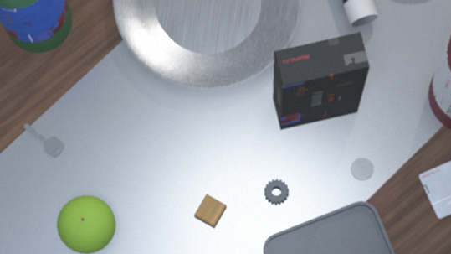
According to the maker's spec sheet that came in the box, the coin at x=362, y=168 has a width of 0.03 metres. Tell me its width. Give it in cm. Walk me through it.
Actual size ≈ 3.0 cm (given)
So the width is 3.0 cm.
